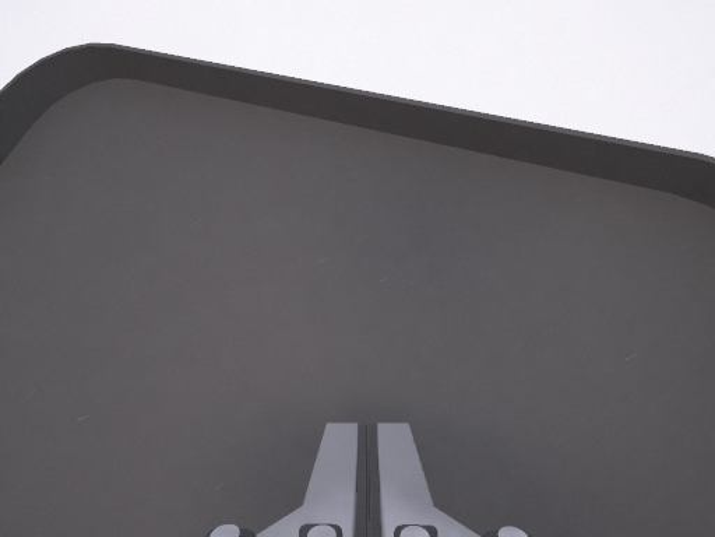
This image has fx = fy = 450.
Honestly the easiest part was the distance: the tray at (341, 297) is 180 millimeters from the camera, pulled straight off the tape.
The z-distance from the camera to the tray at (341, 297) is 180 millimeters.
